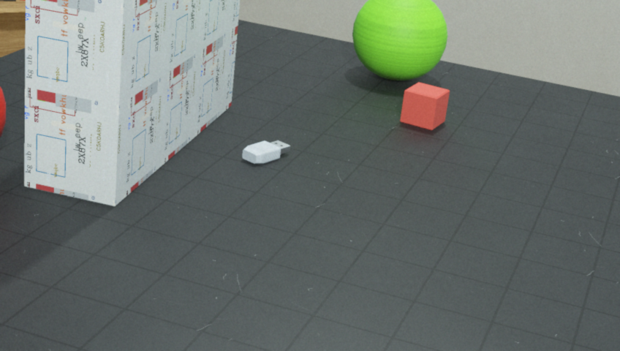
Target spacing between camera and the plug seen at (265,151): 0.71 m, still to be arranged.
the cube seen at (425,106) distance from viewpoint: 0.826 m
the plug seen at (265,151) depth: 0.73 m
